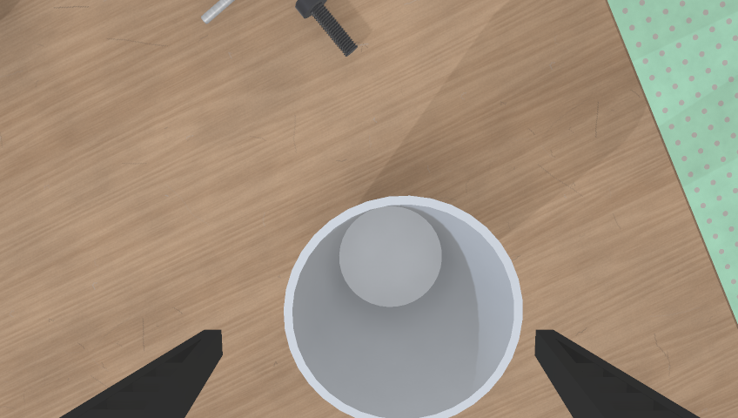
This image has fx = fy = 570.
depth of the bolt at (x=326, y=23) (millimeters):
266
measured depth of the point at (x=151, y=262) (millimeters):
291
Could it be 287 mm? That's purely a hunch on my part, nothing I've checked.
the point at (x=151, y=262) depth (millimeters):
291
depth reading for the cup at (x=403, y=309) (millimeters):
286
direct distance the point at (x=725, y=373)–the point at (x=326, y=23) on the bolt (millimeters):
275
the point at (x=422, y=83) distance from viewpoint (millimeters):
280
